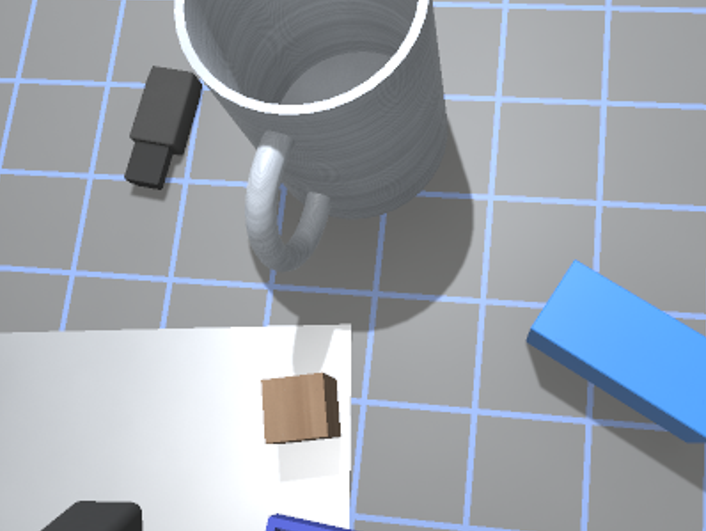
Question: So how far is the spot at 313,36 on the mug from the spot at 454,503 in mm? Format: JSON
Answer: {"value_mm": 197}

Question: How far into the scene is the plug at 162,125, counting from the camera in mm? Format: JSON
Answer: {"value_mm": 308}

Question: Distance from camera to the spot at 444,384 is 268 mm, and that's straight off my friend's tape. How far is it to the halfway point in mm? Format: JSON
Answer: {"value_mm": 134}

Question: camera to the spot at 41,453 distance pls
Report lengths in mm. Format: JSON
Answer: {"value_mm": 292}

